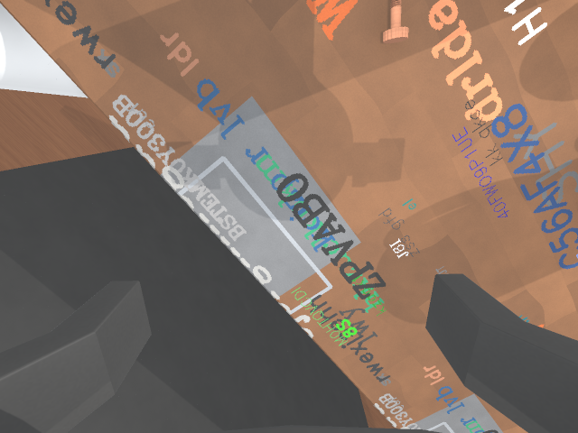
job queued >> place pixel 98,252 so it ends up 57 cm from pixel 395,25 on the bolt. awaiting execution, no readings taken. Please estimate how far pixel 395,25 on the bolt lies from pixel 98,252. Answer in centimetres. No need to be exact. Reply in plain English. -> Measured point to point, pixel 395,25 on the bolt and pixel 98,252 are 58 cm apart.
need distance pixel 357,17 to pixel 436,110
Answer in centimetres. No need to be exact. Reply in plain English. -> The segment joining pixel 357,17 and pixel 436,110 has a length of 8 cm.
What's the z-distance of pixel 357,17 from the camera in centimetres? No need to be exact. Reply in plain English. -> The z-distance from the camera to pixel 357,17 is 17 cm.
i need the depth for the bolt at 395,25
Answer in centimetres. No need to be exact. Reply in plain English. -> The camera depth at the bolt at 395,25 is 16 cm.
